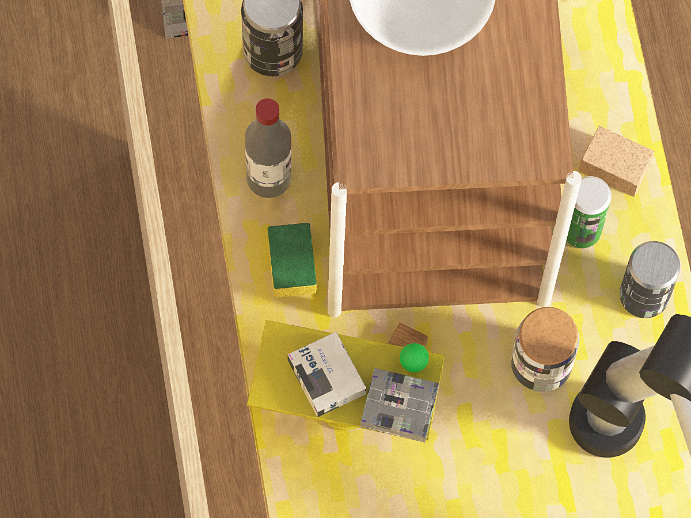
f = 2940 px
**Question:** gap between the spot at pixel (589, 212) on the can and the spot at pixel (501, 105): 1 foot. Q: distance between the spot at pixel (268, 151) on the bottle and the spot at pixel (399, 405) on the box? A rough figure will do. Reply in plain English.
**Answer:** It comes to 1 foot.

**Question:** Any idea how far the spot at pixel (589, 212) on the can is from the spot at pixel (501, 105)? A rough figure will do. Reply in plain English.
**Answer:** The answer is 1 foot.

